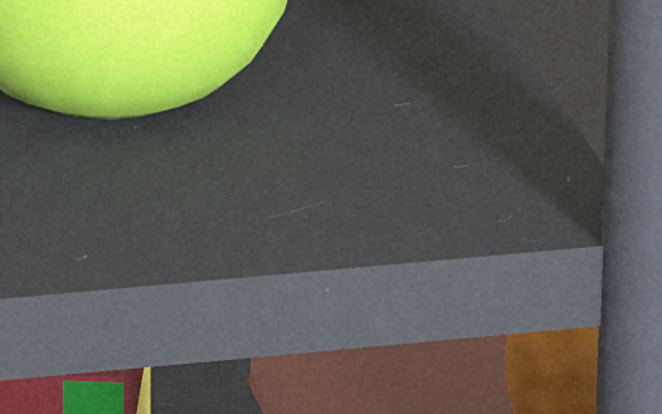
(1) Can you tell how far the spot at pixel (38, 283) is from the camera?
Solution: Estimated at 1008 millimeters.
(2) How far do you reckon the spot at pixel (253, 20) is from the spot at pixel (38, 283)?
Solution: Somewhere around 69 millimeters.
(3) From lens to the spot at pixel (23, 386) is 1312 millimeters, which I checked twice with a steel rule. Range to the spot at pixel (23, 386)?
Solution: That's given as 1312 millimeters.
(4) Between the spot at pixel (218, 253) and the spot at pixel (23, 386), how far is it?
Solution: It comes to 225 millimeters.
